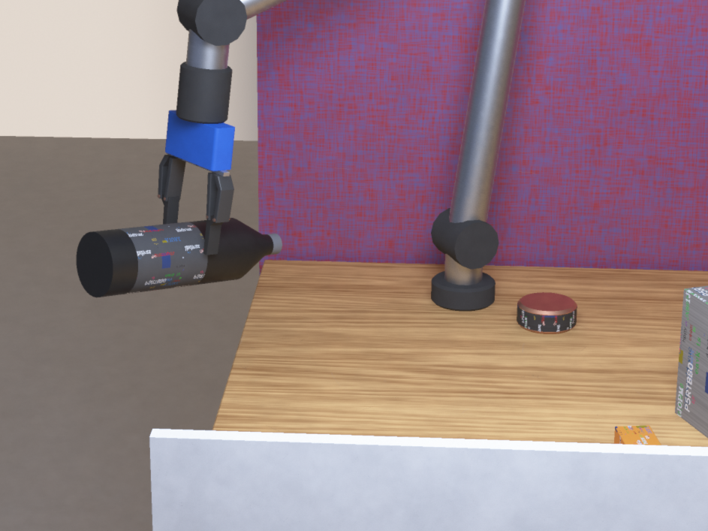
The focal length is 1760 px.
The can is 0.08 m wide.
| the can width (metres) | 0.08 |
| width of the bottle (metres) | 0.08 |
